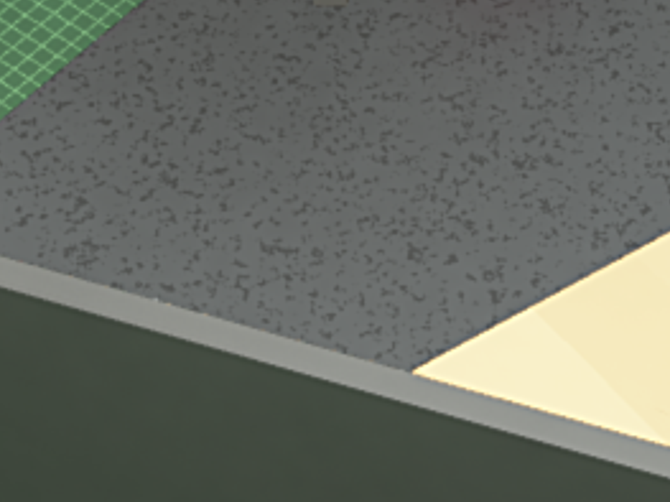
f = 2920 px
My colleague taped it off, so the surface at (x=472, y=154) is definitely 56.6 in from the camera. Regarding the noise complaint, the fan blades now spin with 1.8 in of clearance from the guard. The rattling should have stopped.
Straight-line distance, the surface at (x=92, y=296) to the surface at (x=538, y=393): 23.8 in.
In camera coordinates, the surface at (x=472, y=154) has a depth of 56.6 in.
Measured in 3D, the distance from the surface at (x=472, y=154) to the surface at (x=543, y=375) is 5.5 in.
